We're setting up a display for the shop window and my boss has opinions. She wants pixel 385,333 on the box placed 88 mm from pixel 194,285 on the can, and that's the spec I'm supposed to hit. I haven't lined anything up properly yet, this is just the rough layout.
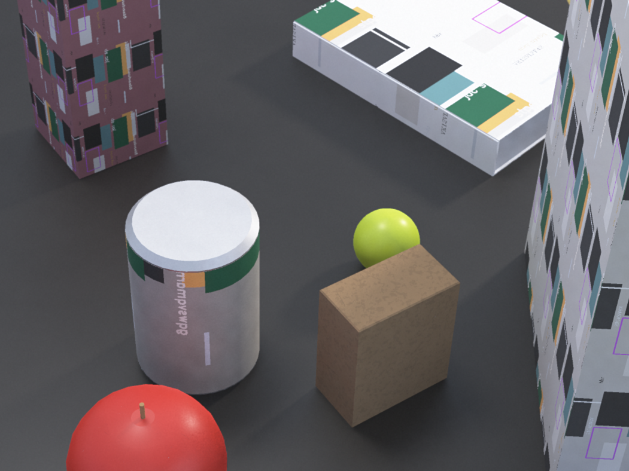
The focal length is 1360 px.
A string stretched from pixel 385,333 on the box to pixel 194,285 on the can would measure 108 mm.
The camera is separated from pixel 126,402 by 701 mm.
